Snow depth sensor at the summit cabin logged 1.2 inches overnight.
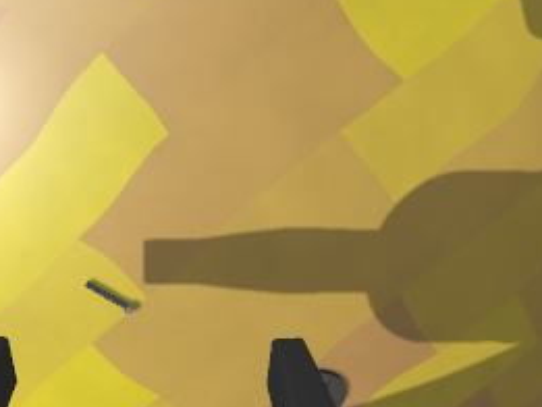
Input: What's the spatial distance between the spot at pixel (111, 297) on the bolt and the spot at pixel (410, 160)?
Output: The straight-line distance between the spot at pixel (111, 297) on the bolt and the spot at pixel (410, 160) is 4.9 inches.
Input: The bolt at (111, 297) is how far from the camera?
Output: The range from the camera to the bolt at (111, 297) is 7.3 inches.
